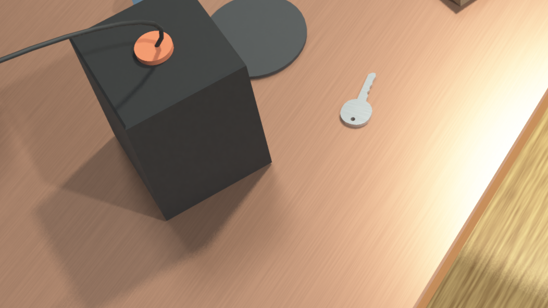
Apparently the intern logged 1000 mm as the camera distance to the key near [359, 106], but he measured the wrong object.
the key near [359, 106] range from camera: 925 mm.
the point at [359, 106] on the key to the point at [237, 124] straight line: 133 mm.
